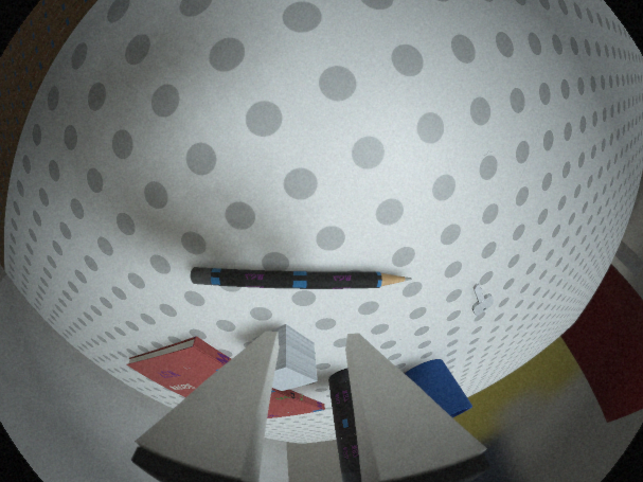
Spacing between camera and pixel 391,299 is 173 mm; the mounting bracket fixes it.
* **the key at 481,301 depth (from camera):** 193 mm
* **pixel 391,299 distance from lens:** 173 mm
